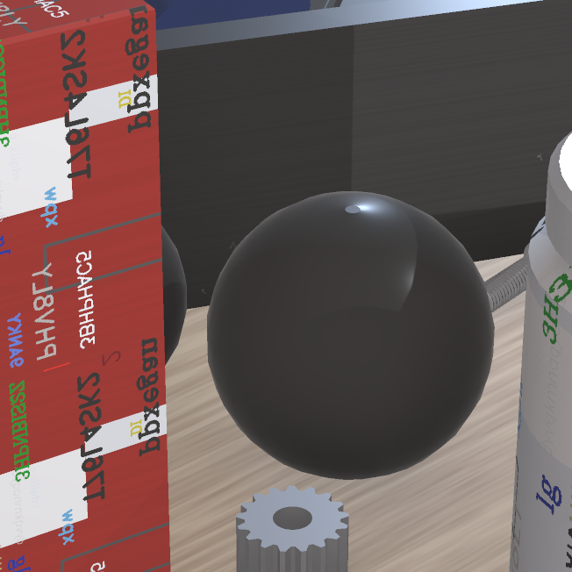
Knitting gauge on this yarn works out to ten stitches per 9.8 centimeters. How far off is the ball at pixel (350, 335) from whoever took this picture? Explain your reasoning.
True span ≈ 6.5 cm
Endpoints: (207, 335), (493, 335)
Span in the image = 493 - 207 = 286 px
Focal length ≈ 2530 px
Depth = focal length · true span / span in the image = 2530 · 6.5 / 286 = 57.5 cm
